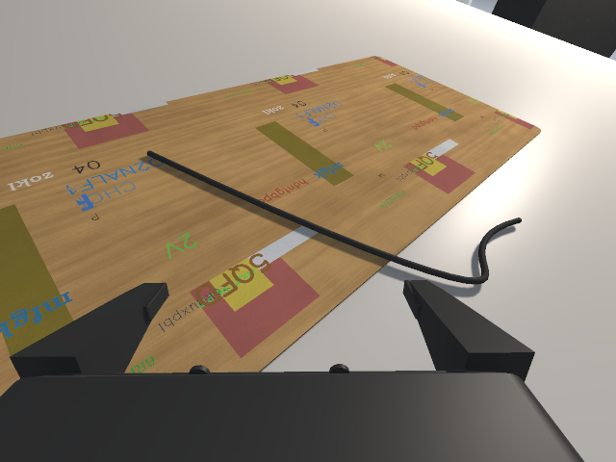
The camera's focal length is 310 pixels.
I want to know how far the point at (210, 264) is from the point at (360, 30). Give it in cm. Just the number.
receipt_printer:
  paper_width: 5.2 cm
56.2
